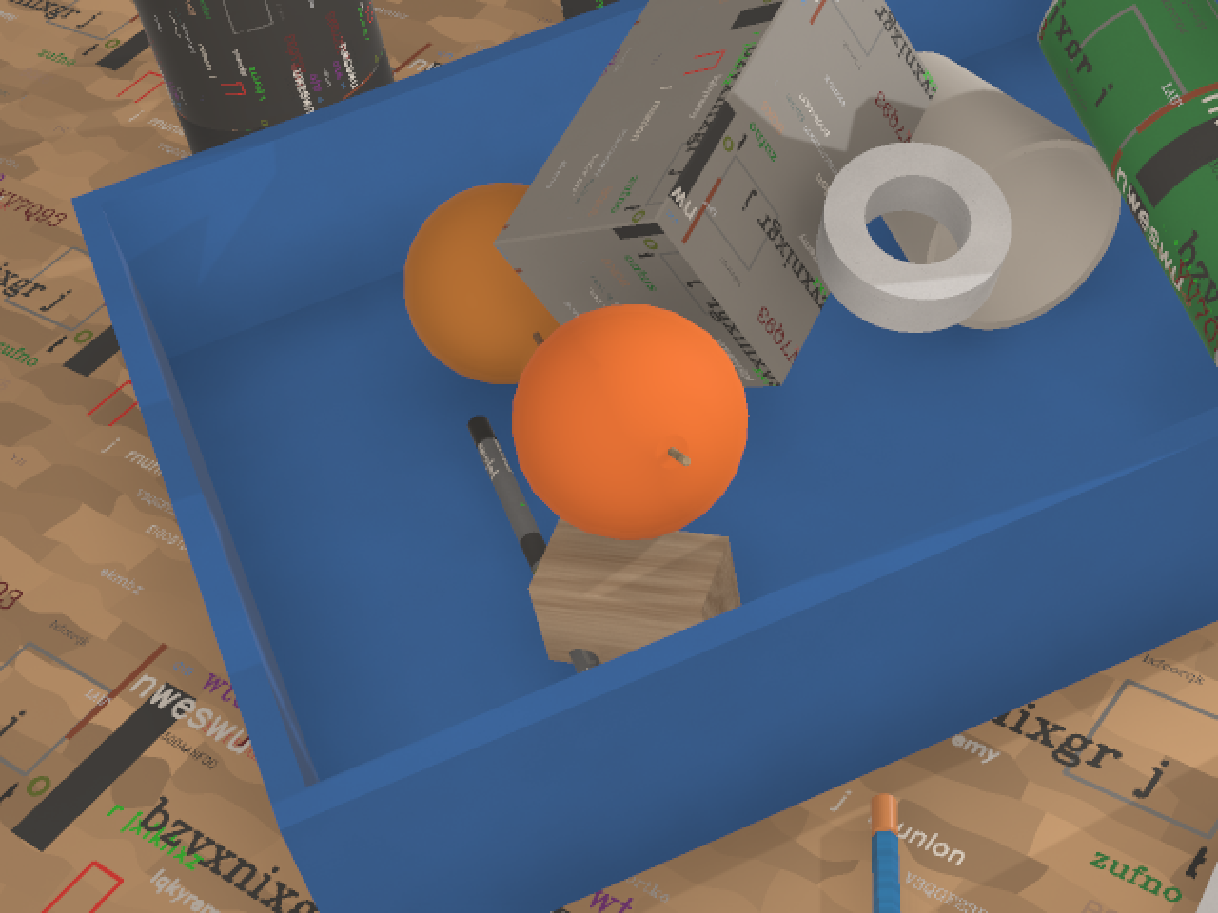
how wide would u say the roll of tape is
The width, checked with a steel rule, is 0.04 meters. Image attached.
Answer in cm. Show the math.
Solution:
Real size = 4.0 cm, as given
So the width is 4.0 cm.
